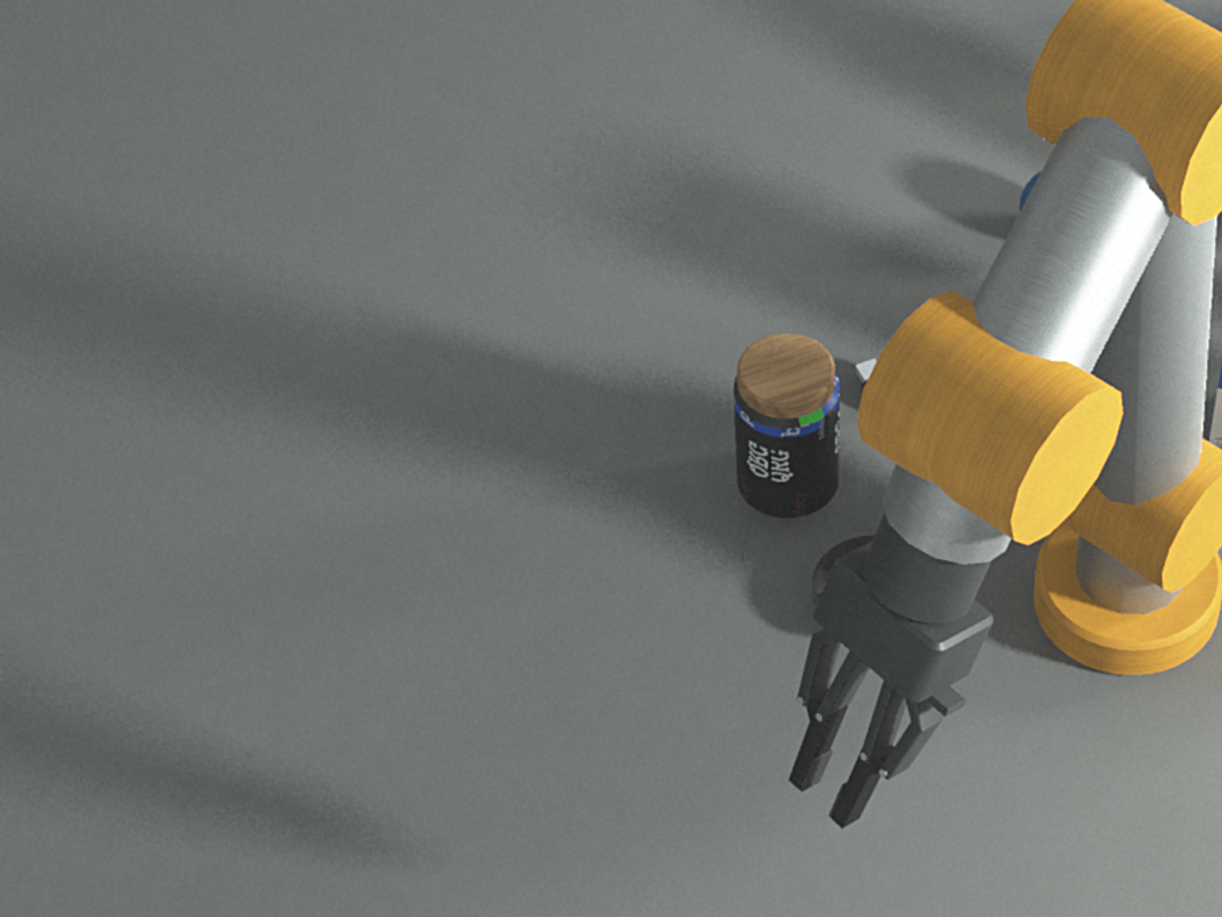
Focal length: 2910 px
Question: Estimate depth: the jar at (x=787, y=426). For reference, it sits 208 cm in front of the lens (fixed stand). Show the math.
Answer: Distance ~ 208.0 cm (from the question)
So the depth is 208.0 cm.
